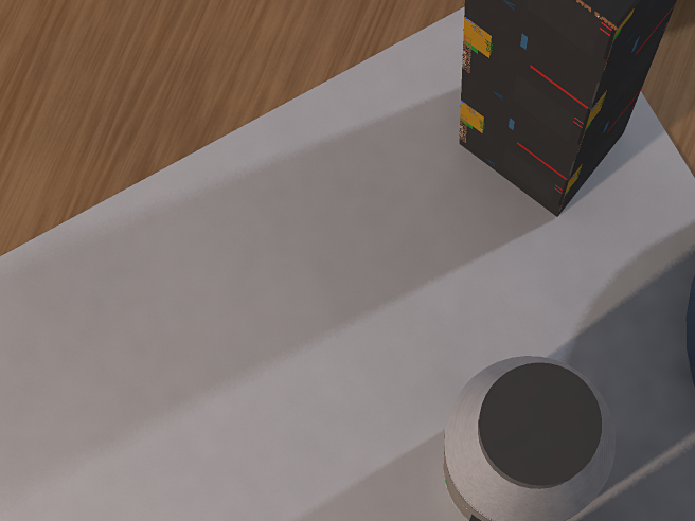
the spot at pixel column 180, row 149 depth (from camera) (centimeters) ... 54.3
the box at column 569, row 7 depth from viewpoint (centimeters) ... 36
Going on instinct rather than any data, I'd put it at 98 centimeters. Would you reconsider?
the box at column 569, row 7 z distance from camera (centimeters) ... 36
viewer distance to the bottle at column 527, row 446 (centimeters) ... 37.2
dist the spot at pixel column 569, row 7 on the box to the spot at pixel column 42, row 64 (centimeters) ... 25
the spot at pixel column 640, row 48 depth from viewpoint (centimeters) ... 41.4
